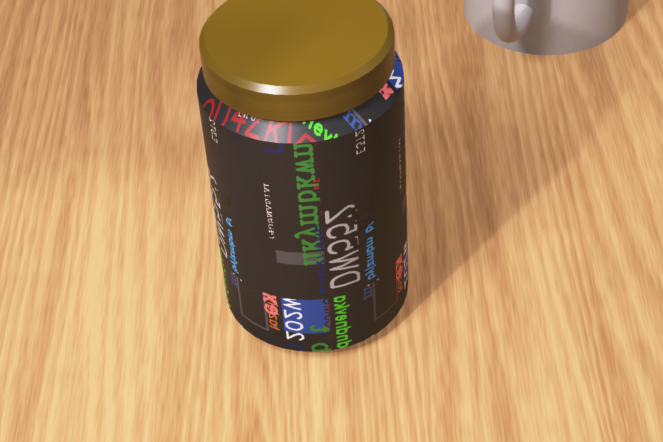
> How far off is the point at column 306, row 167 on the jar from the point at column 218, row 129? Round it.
3 cm.
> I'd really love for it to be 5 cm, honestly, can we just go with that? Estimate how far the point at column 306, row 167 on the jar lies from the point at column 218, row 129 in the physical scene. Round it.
3 cm.
